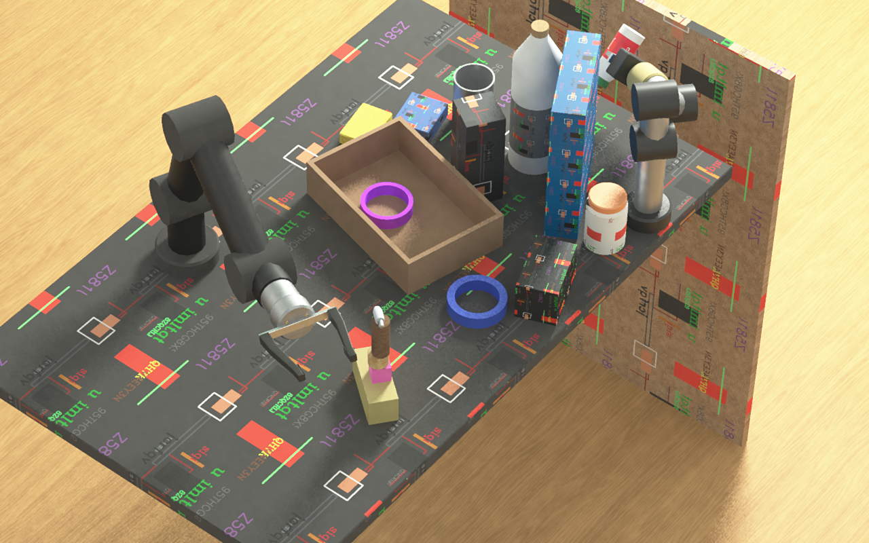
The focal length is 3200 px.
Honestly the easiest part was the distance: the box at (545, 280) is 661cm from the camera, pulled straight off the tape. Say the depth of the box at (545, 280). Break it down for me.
Depth ≈ 661.0 cm (as stated)
So the depth is 661.0 cm.
